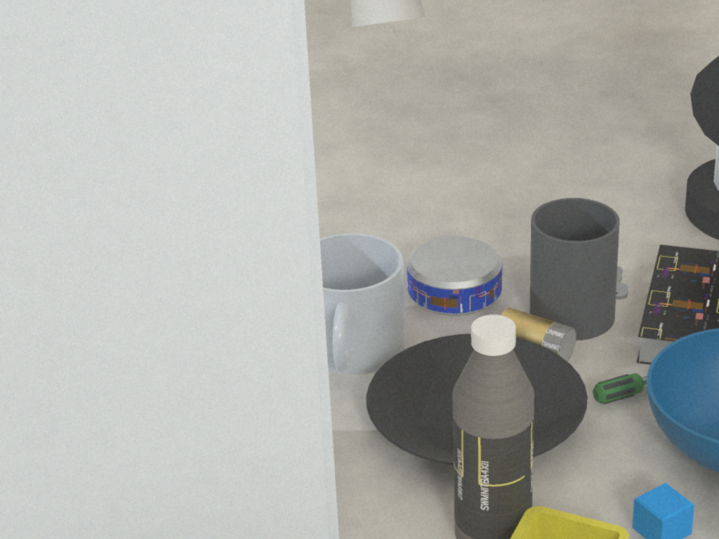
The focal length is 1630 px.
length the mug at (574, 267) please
4.4 inches

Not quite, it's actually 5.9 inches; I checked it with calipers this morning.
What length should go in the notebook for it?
5.9 inches

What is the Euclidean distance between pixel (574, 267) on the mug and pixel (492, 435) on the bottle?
14.8 inches

